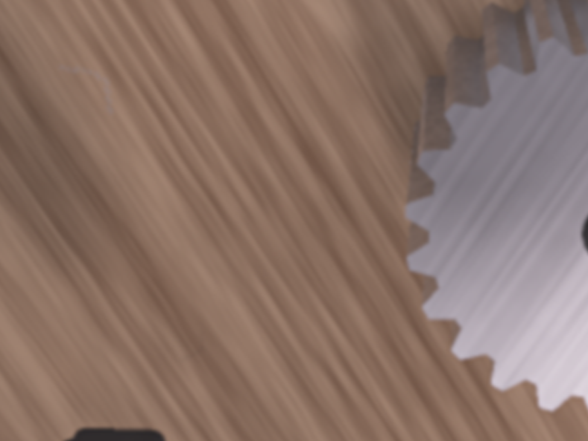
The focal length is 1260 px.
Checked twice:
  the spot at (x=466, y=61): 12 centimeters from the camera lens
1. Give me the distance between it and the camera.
12 centimeters.
